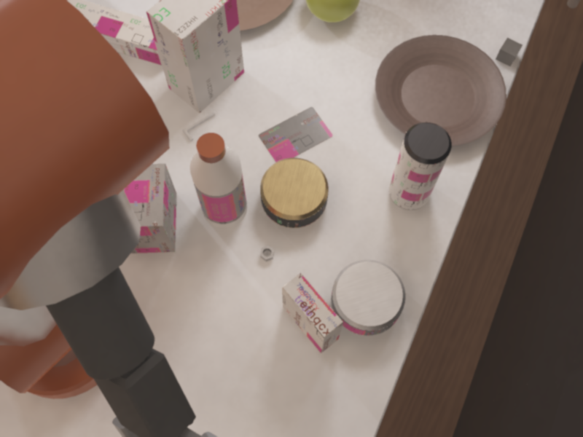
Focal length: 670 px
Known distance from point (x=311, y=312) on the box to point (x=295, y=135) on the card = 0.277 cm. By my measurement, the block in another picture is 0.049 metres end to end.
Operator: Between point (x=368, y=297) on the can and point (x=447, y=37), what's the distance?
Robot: 0.398 metres
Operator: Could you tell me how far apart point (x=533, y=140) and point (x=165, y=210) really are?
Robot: 1.228 metres
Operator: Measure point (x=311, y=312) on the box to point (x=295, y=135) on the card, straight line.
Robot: That 0.277 cm doesn't fit this picture. I'd estimate 0.277 metres.
